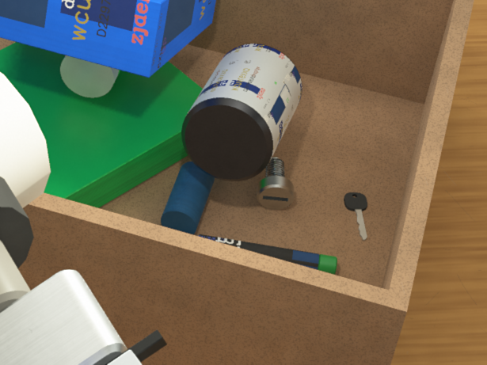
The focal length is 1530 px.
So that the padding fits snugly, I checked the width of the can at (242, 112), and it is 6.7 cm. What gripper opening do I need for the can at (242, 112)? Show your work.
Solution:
True size ≈ 6.7 cm, as given
There's nothing to calculate: the width is 6.7 cm.
